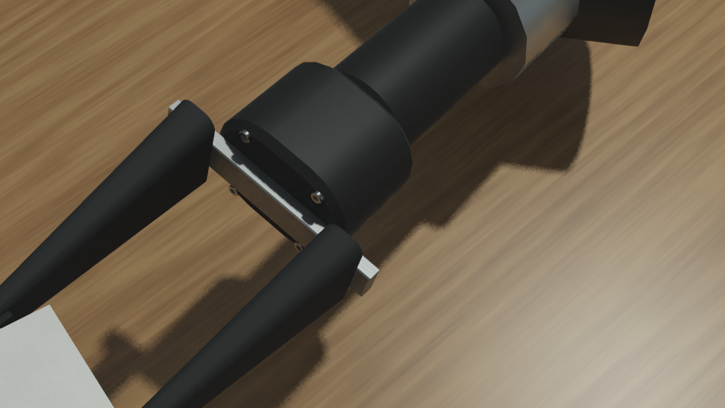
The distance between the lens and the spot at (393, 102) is 16 in.
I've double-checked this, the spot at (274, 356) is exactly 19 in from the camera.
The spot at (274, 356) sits 19 in from the camera.
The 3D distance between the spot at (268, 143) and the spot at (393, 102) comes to 2 in.
